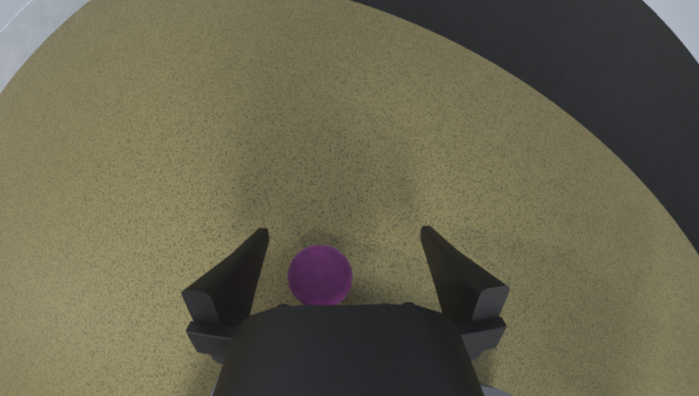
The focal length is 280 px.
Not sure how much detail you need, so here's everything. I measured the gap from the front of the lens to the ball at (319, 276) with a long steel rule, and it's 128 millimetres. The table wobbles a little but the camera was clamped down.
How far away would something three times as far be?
384 millimetres
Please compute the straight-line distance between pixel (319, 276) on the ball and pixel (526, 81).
555 millimetres
